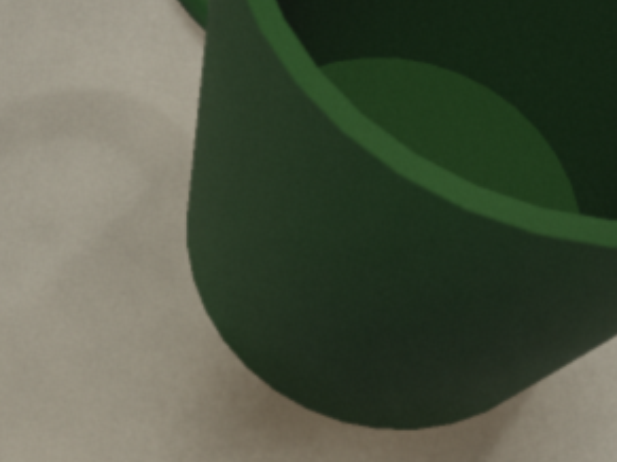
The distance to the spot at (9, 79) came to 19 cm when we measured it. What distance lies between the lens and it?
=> 19 cm
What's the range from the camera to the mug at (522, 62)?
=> Approximately 19.1 cm
